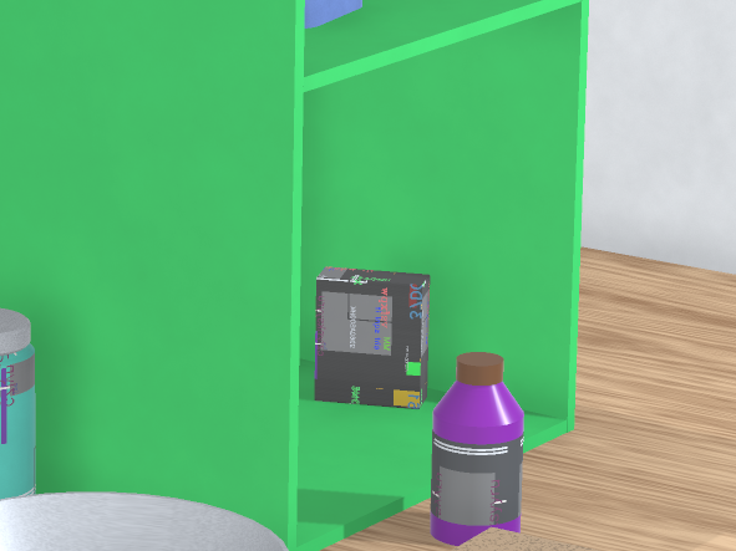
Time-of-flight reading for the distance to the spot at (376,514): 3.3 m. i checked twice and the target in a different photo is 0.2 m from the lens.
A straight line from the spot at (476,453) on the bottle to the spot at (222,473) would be 0.2 m long.
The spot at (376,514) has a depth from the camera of 3.3 m.
